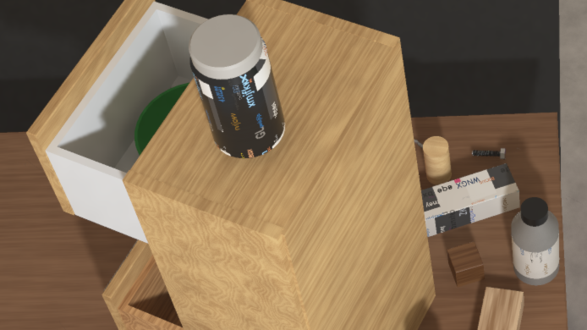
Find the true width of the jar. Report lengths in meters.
0.06 m
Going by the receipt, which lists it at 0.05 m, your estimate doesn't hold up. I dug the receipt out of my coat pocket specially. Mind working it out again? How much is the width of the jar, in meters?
0.05 m
